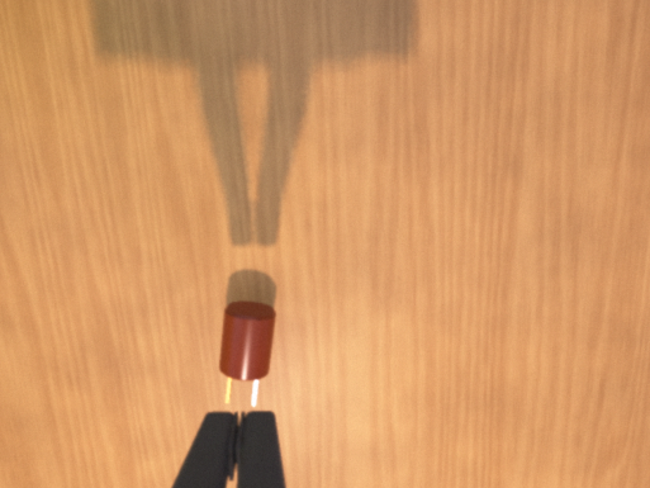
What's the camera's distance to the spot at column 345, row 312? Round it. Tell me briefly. 17 cm or so.
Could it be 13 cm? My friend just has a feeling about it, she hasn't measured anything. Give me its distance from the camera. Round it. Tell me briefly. Estimated at 17 cm.
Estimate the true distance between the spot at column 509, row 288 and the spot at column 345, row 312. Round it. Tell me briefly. Around 8 cm.
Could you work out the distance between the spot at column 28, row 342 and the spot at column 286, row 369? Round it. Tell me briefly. 14 cm or so.
